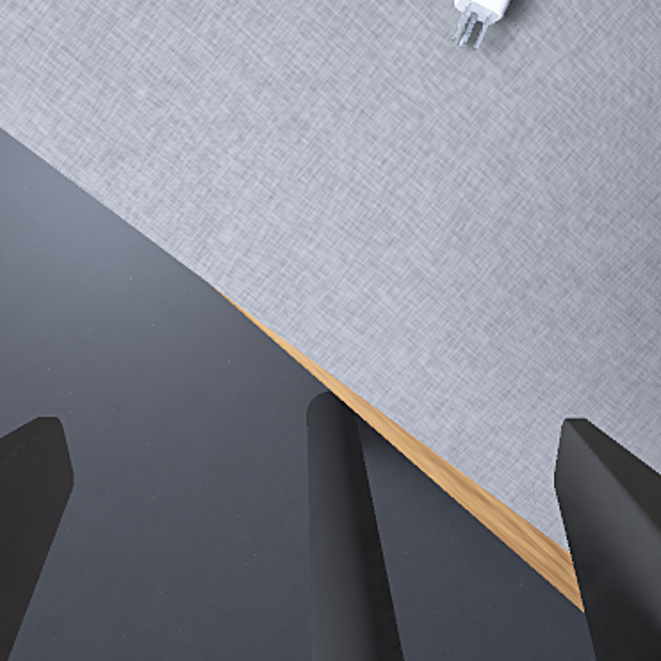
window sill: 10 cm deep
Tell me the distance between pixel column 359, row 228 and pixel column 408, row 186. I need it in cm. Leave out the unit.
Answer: 3.9
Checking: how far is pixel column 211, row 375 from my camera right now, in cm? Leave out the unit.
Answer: 129.8
